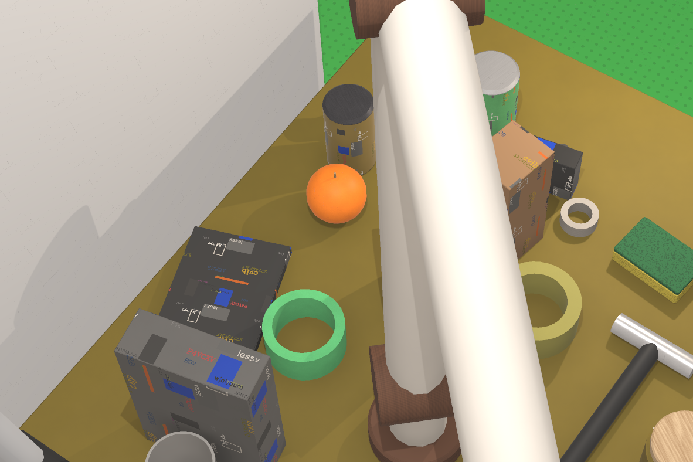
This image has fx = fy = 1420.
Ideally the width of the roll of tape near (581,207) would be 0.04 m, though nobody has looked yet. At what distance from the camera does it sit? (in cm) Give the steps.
True span ≈ 4.8 cm
Edge pixels: (561, 213), (597, 221)
Apparent span = √((597 - 561)² + (221 - 213)²) = 37 px
Distance from the camera = focal length × true span / apparent span = 1420 × 4.8 / 37 = 184.2 cm
